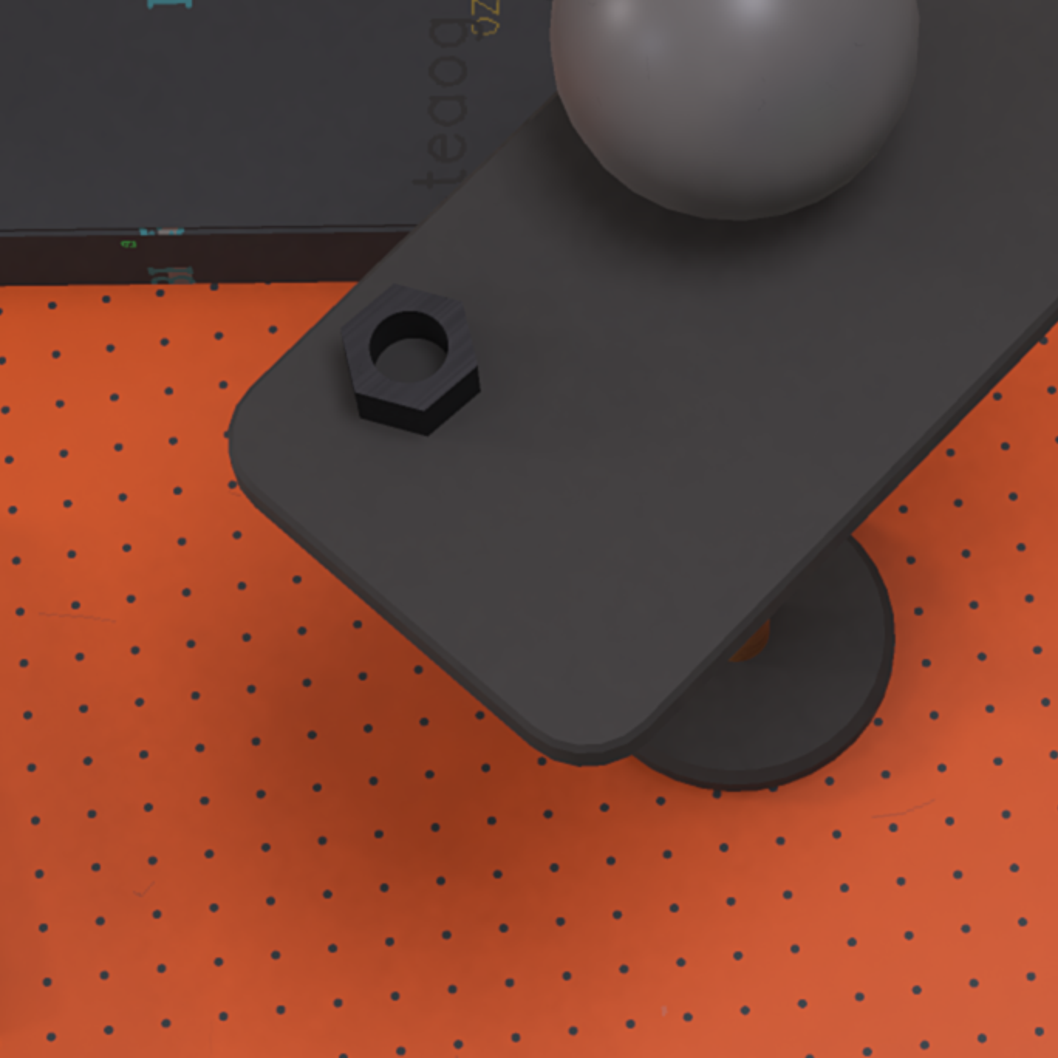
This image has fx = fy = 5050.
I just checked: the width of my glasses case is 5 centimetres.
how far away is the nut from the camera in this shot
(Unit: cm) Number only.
78
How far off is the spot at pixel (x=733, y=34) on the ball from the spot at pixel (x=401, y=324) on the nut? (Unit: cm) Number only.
7
